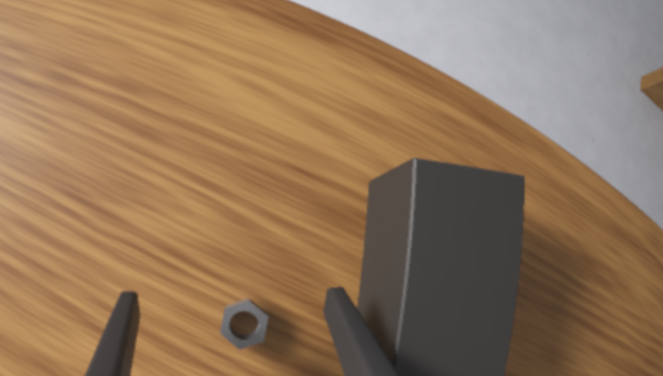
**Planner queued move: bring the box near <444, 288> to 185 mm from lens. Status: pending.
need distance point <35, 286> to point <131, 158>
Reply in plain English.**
A string stretched from point <35, 286> to point <131, 158> would measure 80 mm.

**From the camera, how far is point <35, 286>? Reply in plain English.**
The z-distance from the camera to point <35, 286> is 171 mm.

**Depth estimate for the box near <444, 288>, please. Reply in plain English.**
The camera sees the box near <444, 288> at a depth of 144 mm.

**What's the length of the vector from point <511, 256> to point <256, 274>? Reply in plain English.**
A string stretched from point <511, 256> to point <256, 274> would measure 109 mm.

